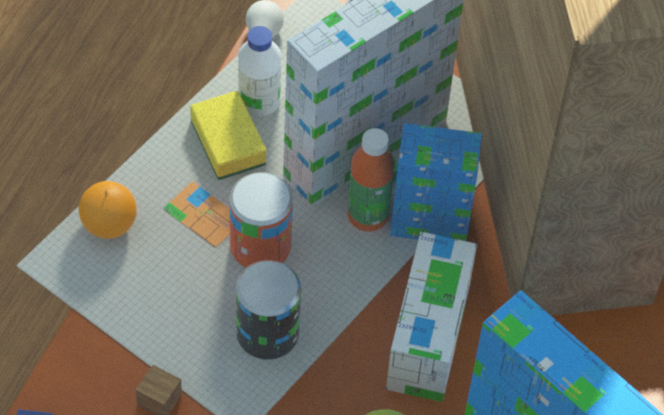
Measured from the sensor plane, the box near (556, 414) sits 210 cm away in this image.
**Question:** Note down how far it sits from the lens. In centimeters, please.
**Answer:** 210 cm

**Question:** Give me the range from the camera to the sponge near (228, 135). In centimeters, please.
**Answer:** 255 cm

